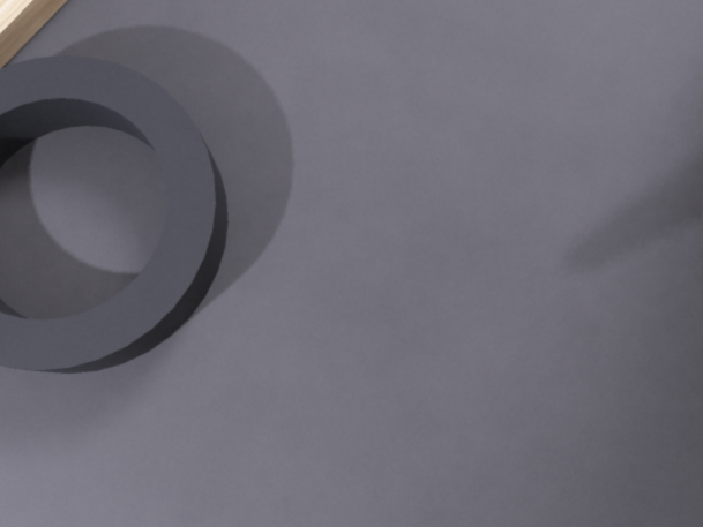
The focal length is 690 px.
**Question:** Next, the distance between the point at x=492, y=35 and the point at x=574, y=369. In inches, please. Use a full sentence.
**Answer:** The vector from the point at x=492, y=35 to the point at x=574, y=369 has a length of 5.1 in.

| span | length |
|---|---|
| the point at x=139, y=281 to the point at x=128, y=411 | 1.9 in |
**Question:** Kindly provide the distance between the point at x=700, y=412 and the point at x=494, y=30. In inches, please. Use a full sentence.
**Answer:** Going straight from the point at x=700, y=412 to the point at x=494, y=30 covers 6.2 in.

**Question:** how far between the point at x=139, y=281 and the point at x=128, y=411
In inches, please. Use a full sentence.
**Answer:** A straight line from the point at x=139, y=281 to the point at x=128, y=411 would be 1.9 in long.

